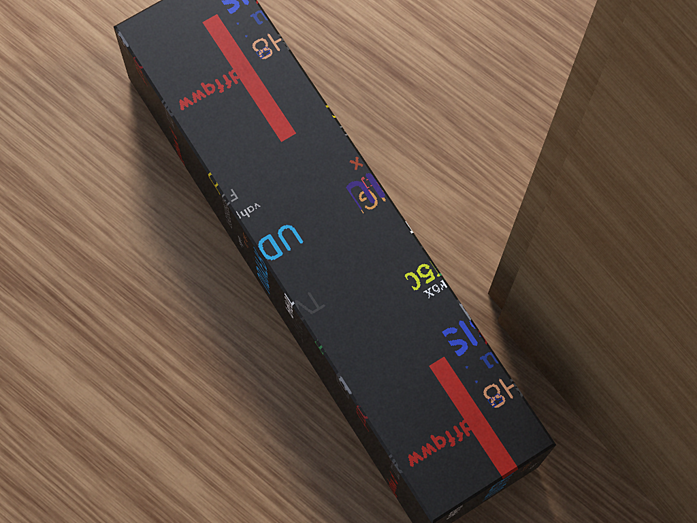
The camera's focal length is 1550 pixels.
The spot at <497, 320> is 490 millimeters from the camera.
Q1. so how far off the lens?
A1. Seen from the camera, the spot at <497, 320> lies at a depth of 490 millimeters.

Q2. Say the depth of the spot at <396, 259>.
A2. In camera coordinates, the spot at <396, 259> has a depth of 454 millimeters.

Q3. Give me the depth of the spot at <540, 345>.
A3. The spot at <540, 345> is at a depth of 468 millimeters.

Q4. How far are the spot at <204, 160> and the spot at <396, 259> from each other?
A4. The distance from the spot at <204, 160> to the spot at <396, 259> is 65 millimeters.

